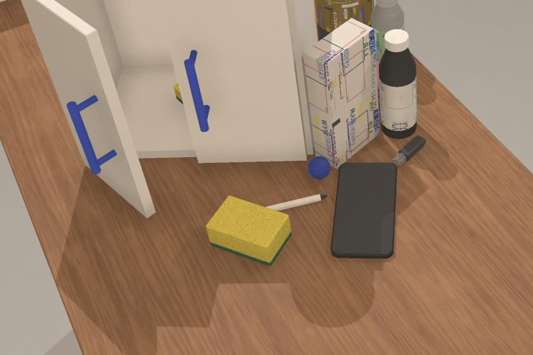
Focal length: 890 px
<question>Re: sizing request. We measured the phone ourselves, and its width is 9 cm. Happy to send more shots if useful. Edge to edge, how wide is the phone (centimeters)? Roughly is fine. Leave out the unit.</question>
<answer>9</answer>
